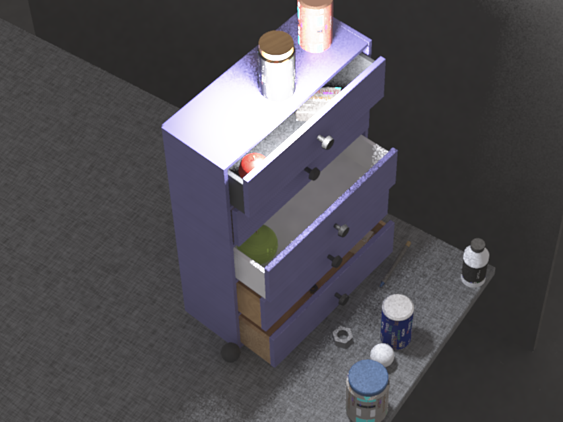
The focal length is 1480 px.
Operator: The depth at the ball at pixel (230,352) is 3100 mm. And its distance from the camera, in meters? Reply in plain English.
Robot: The camera is 3.1 m from the ball at pixel (230,352).
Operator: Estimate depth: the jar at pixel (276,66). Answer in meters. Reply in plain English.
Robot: The depth is 2.68 m.
